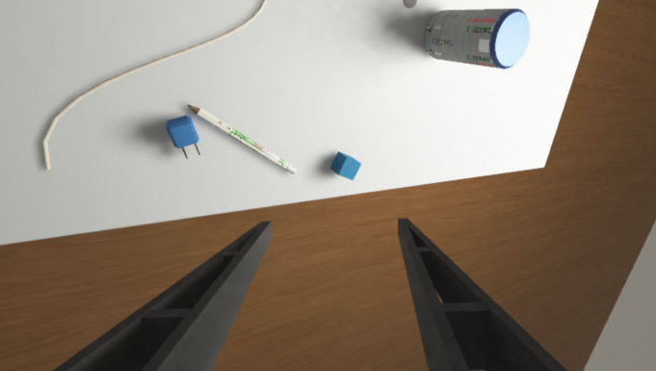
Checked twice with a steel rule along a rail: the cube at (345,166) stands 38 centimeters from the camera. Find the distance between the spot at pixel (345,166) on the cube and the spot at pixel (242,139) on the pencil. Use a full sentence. Going straight from the spot at pixel (345,166) on the cube to the spot at pixel (242,139) on the pencil covers 11.5 centimeters.
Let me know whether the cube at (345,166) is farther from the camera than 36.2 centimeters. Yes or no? Yes.
